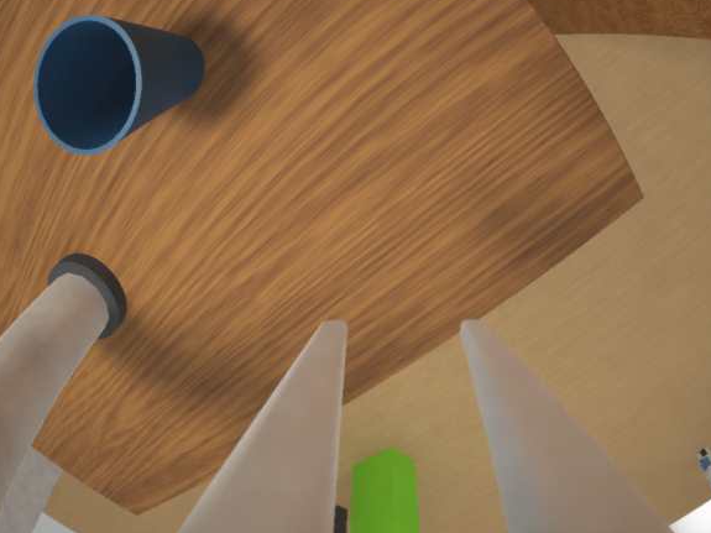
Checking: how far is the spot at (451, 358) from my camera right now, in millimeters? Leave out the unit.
1434
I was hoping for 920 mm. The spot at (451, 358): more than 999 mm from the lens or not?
Yes.
